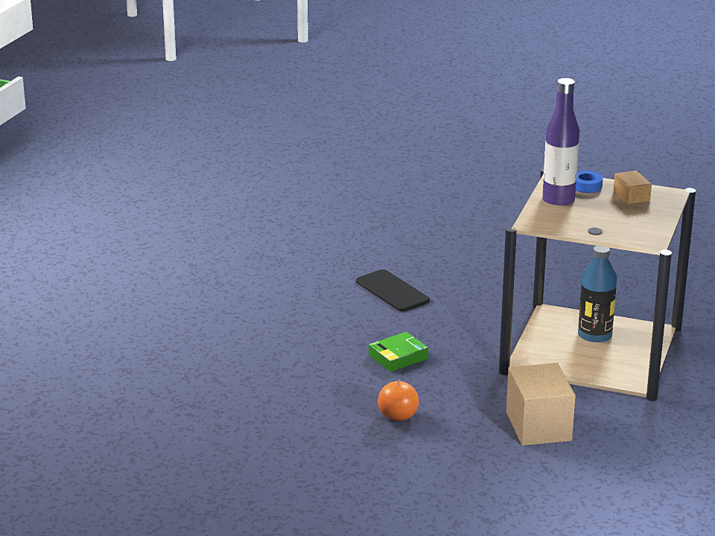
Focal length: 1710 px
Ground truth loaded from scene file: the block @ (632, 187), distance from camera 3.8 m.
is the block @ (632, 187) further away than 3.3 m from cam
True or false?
true
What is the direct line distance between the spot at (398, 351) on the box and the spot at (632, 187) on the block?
In the real scene, the spot at (398, 351) on the box and the spot at (632, 187) on the block are separated by 0.6 m, point to point.
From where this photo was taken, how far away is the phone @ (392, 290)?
The distance from the camera to the phone @ (392, 290) is 4.2 m.
